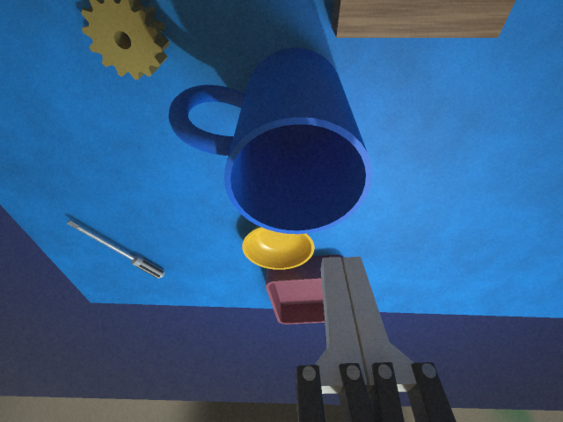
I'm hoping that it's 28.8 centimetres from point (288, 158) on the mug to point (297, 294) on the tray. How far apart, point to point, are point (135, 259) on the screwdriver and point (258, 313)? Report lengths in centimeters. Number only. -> 172.5
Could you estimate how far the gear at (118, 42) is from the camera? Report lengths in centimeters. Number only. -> 16.9
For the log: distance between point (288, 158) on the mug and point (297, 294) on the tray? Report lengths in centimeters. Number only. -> 24.8
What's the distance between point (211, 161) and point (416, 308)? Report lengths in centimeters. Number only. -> 38.1
